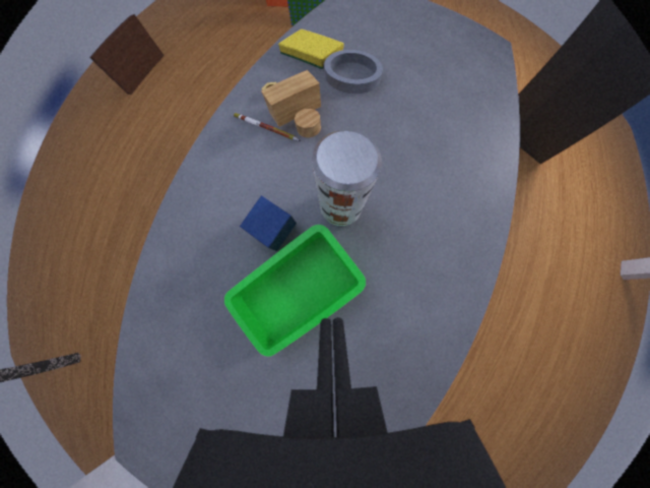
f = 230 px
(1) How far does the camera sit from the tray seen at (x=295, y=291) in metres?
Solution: 0.282
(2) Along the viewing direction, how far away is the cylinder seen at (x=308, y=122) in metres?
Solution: 0.285
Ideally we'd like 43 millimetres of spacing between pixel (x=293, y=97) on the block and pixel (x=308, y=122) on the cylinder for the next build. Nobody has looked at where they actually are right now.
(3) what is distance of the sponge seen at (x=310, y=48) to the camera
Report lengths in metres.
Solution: 0.306
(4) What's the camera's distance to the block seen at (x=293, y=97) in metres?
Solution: 0.268
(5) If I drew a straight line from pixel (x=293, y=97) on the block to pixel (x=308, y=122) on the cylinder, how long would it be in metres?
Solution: 0.042
